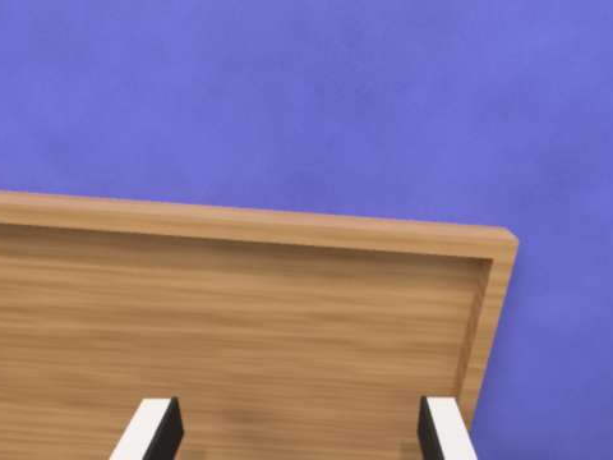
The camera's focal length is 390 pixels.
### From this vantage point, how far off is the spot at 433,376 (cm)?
roughly 15cm

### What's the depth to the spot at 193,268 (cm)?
roughly 14.1cm

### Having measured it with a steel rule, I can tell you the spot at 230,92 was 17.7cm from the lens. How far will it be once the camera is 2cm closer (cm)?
15.7cm

